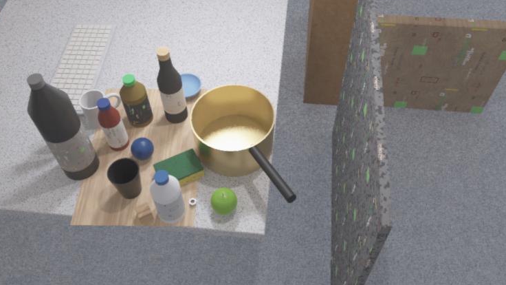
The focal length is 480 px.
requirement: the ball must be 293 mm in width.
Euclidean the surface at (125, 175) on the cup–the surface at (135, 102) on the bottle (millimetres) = 181
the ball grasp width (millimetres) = 54
